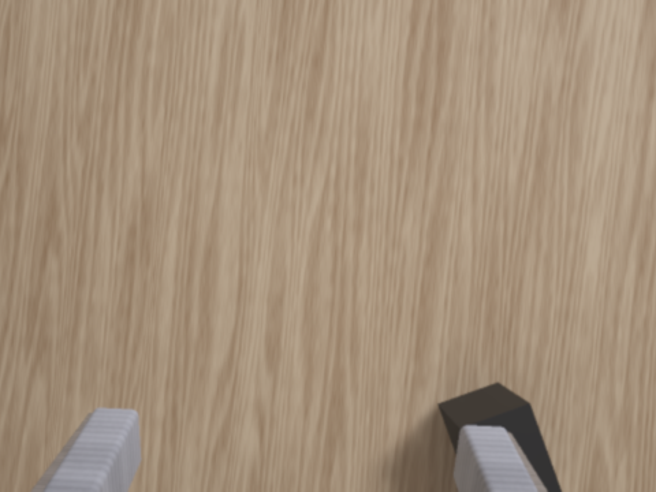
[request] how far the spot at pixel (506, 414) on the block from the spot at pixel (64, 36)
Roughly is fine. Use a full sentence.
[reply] The vector from the spot at pixel (506, 414) on the block to the spot at pixel (64, 36) has a length of 9 inches.
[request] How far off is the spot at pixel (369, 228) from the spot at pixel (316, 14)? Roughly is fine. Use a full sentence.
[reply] The straight-line distance between the spot at pixel (316, 14) and the spot at pixel (369, 228) is 4 inches.
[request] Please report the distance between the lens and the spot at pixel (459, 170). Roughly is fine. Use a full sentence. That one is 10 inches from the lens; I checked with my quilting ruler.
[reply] In camera coordinates, the spot at pixel (459, 170) has a depth of 10 inches.
